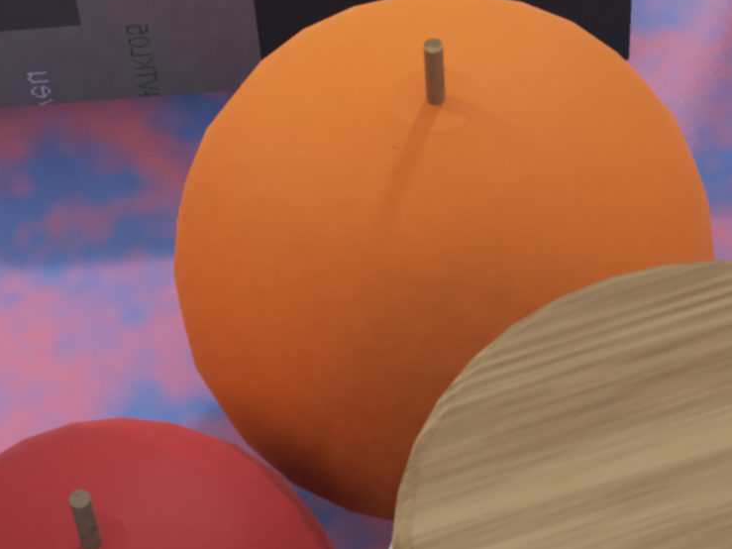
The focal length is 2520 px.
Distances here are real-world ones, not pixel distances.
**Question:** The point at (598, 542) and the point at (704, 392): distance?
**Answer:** Approximately 1.9 centimeters.

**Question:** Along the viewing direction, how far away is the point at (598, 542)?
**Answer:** Somewhere near 23.1 centimeters.

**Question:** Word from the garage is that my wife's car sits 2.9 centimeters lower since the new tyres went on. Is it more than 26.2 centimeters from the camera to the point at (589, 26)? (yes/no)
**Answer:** Yes.

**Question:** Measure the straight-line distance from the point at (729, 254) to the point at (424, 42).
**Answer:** Around 8.3 centimeters.

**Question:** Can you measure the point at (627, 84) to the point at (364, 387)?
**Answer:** They're about 5.6 centimeters apart.

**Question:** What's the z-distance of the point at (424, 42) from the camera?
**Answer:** About 33.3 centimeters from the camera.

